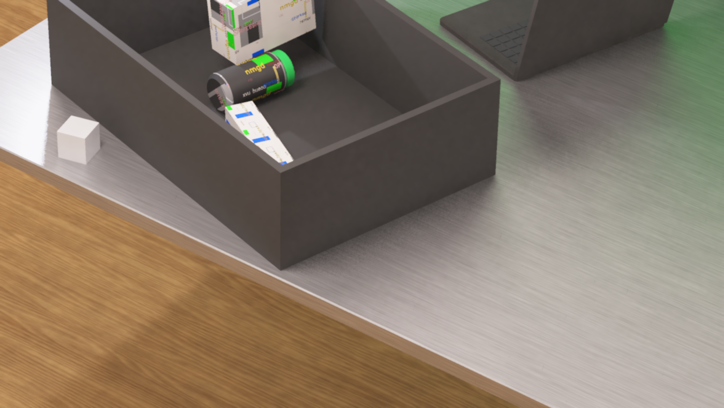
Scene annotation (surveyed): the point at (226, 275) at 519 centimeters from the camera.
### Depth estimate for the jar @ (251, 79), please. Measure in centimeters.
429

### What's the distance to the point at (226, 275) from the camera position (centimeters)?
519

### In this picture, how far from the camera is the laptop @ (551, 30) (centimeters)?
435

